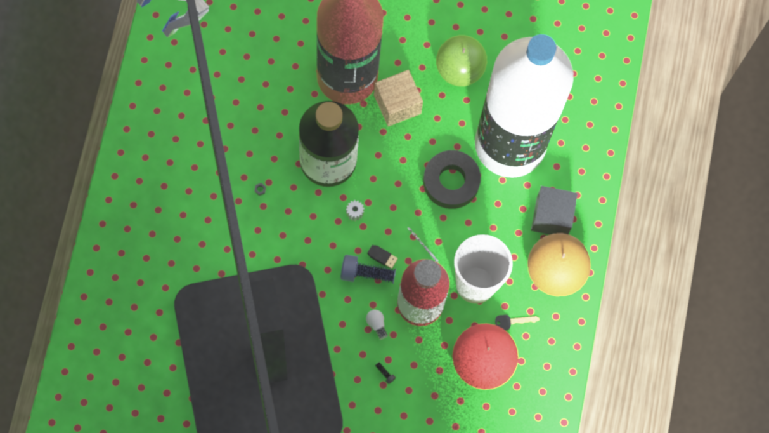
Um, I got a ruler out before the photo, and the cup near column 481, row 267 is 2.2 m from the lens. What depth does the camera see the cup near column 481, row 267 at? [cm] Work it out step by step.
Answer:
Depth = 220.0 cm (from the question)
No estimate is needed, so the answer is 220.0 cm.
